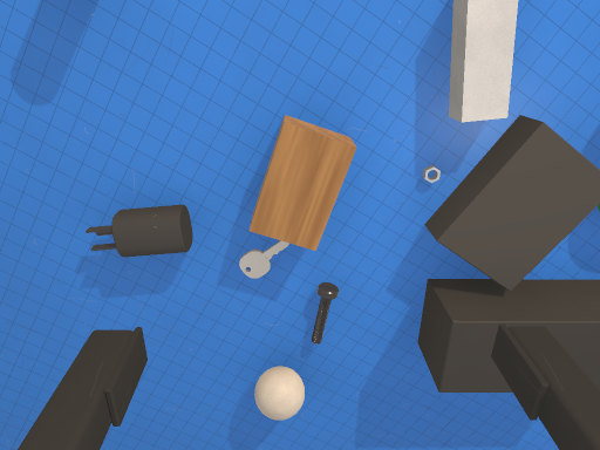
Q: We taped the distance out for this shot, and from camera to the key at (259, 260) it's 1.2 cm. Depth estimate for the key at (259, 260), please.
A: It looks closer to 30.4 cm, so I'd double-check that 1.2 cm.
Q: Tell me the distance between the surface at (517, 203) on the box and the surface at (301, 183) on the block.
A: 13.4 cm.
